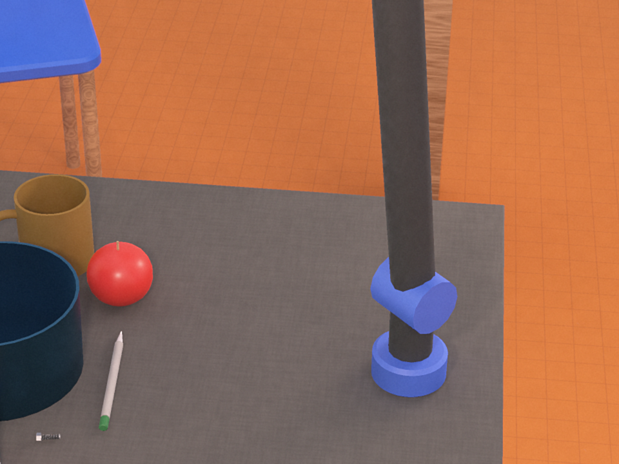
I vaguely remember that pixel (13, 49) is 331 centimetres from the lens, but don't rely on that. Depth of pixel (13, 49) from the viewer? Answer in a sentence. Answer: Its depth is about 268 centimetres.
